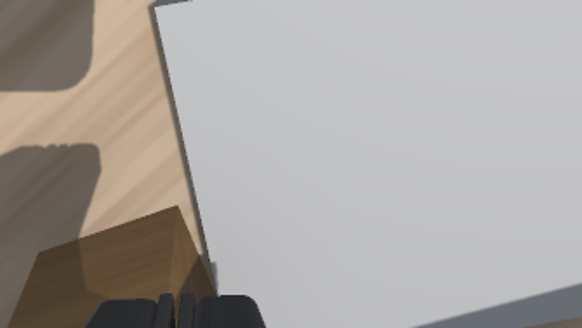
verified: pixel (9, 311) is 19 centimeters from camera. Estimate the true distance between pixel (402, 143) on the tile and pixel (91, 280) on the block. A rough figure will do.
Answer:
I get 6 centimeters.
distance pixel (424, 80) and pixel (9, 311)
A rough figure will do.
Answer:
10 centimeters
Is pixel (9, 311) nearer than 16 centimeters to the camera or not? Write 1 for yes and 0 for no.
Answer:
0
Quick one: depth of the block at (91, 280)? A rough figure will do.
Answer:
16 centimeters from the camera.
